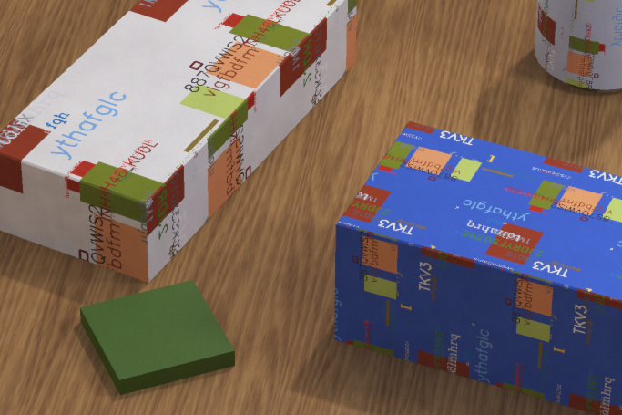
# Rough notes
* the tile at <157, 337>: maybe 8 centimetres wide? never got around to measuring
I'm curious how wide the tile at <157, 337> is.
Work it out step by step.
Depth ≈ 141.7 cm
Edge pixels: (98, 351), (217, 321)
Size in pixels = √((217 − 98)² + (351 − 321)²) = 123 px
Focal length ≈ 3090 px
True size = depth × size in pixels ÷ focal length = 141.7 × 123 ÷ 3090 = 5.6 cm
